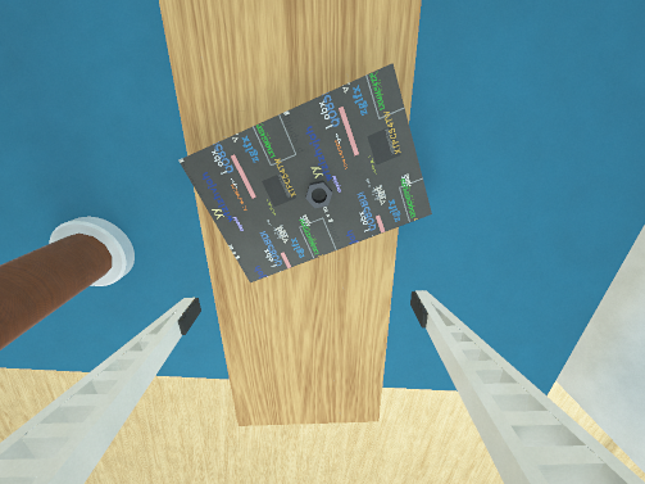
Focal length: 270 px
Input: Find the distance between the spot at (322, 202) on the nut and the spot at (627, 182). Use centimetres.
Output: 38.9 cm.
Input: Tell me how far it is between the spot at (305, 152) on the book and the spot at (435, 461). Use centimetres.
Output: 200.8 cm.
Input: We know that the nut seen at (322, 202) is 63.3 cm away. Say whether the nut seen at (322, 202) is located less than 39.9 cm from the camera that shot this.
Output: No.
